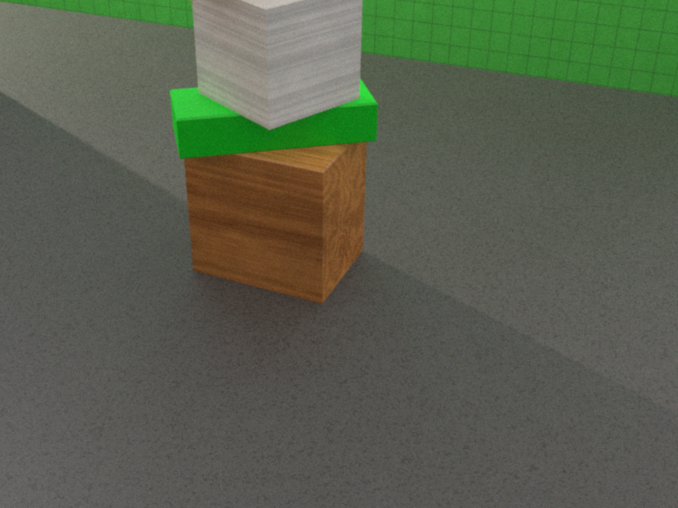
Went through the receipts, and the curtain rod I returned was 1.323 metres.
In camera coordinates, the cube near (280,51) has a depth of 0.446 metres.
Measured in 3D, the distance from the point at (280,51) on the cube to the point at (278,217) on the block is 0.096 metres.
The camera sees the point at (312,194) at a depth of 0.486 metres.
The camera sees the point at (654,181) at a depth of 0.654 metres.
